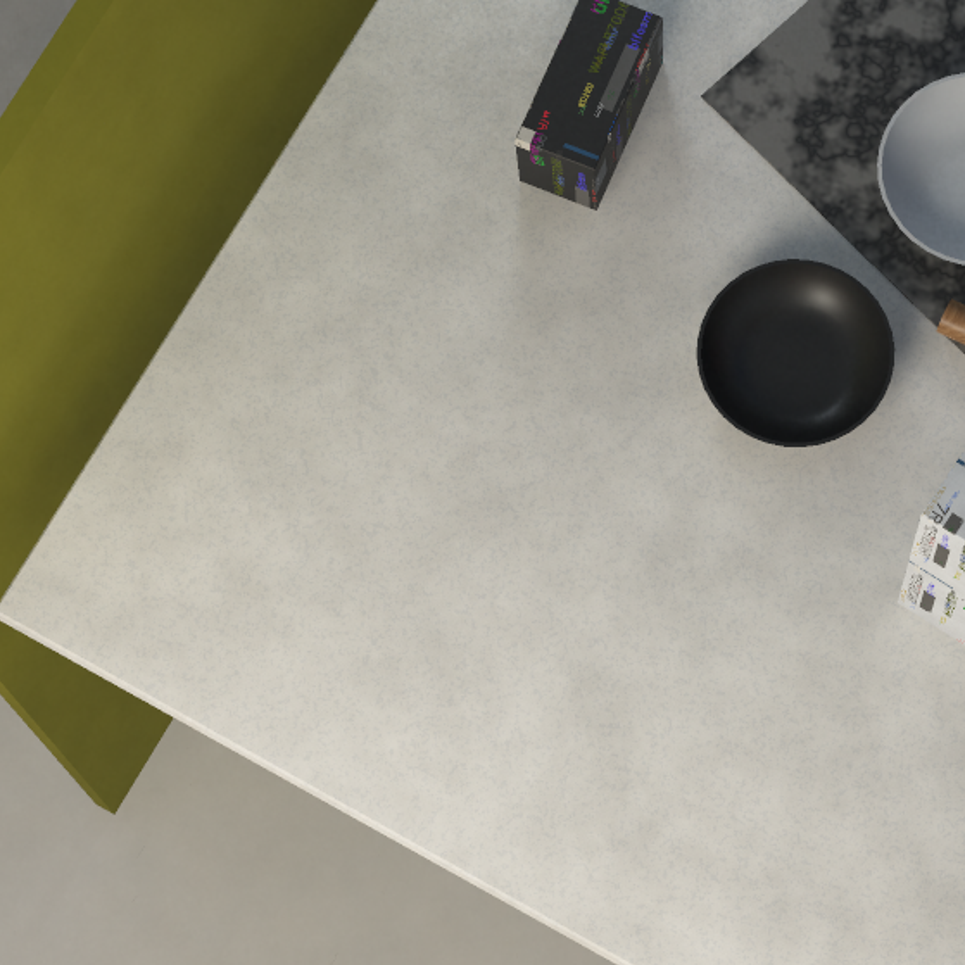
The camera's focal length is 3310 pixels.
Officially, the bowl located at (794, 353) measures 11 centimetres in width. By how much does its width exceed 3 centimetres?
8 centimetres
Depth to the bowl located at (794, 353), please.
188 centimetres
